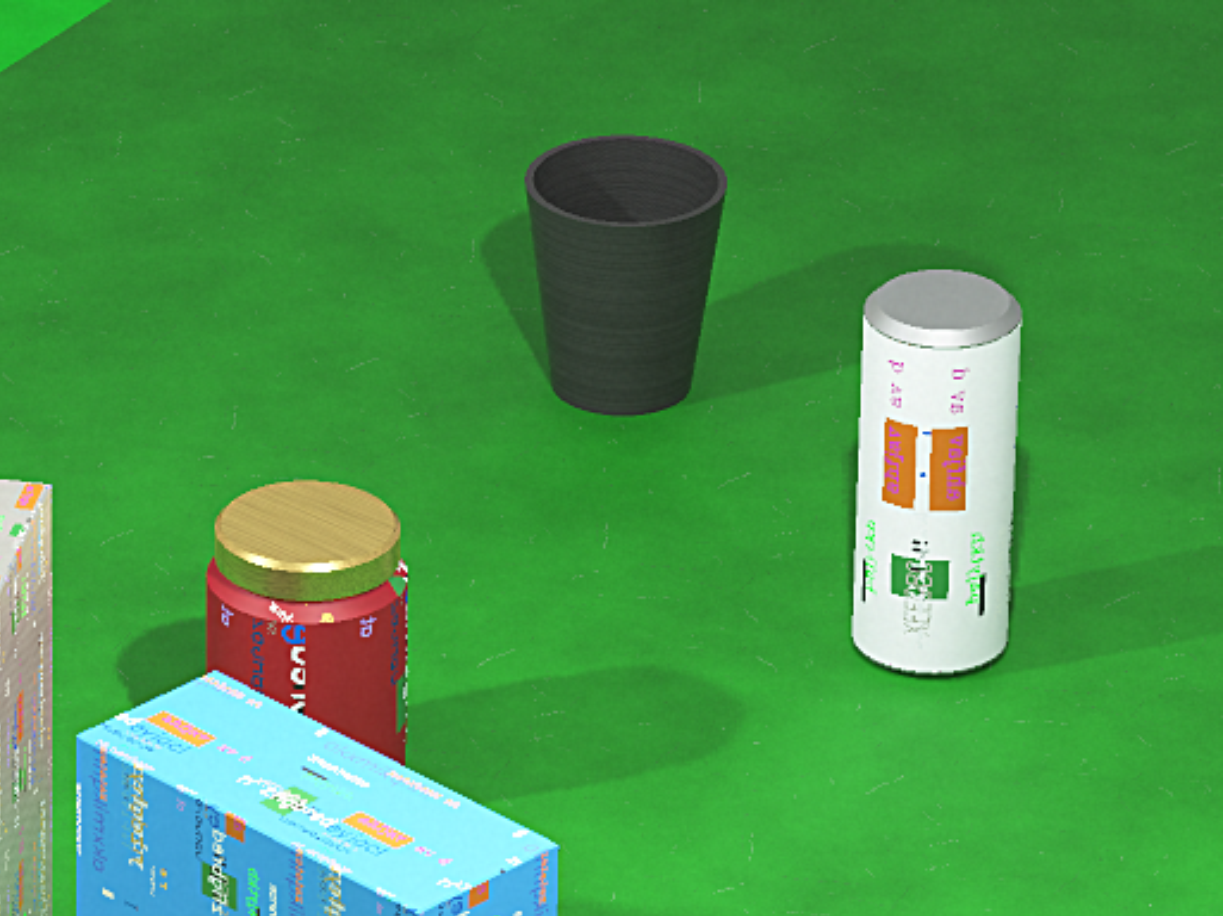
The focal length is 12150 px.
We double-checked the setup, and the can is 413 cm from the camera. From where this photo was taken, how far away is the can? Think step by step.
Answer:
Distance ≈ 413.0 cm, as given
There's nothing to calculate: the depth is 413.0 cm.
